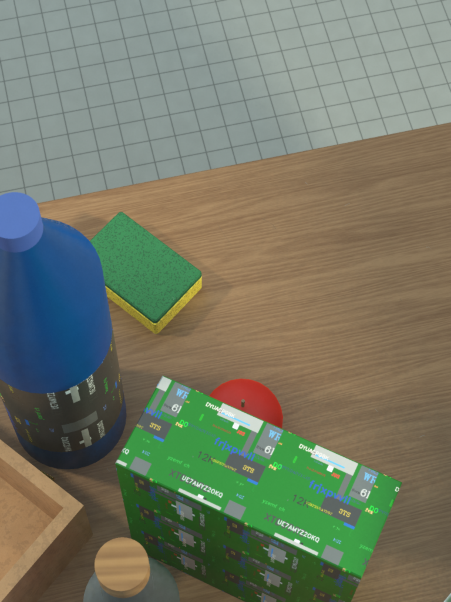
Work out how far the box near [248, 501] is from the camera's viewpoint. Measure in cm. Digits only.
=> 73.7
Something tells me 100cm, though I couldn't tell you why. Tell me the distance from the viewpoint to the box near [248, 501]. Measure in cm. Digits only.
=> 73.7
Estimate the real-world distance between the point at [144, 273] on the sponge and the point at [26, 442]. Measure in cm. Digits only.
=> 16.8
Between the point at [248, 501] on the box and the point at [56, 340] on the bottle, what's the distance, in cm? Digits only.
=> 15
